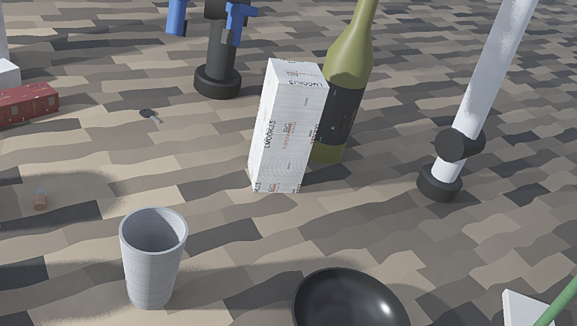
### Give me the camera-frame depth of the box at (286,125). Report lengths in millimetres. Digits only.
668

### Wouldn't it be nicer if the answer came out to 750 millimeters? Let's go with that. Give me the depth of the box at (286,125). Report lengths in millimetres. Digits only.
668

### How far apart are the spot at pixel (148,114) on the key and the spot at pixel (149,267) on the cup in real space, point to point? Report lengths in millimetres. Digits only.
414

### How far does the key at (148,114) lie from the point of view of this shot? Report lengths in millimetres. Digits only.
835

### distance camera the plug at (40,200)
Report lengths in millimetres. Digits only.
615

